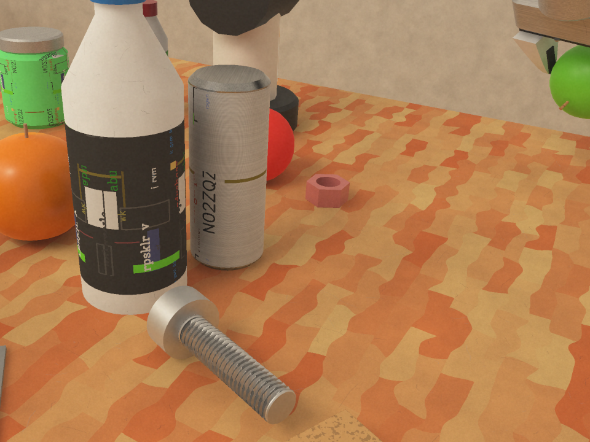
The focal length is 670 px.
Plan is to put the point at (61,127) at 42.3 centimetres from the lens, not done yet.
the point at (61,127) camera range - 70.1 centimetres
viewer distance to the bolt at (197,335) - 35.8 centimetres
